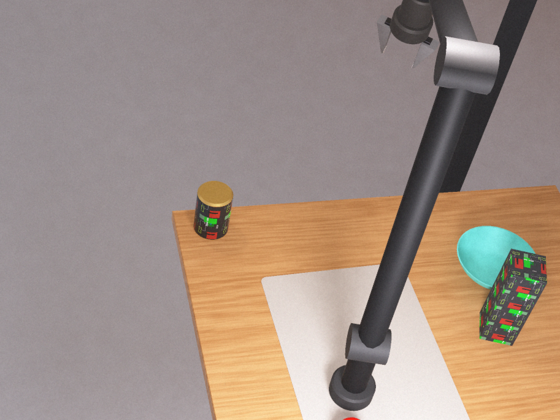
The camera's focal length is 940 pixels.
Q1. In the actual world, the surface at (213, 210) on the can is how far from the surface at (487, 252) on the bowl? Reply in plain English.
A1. It comes to 0.62 m.

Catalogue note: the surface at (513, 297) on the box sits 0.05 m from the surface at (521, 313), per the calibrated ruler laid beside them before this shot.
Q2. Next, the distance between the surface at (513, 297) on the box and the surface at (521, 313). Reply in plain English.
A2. Based on your figure, 0.05 m.

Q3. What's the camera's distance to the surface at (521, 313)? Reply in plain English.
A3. The depth is 1.83 m.

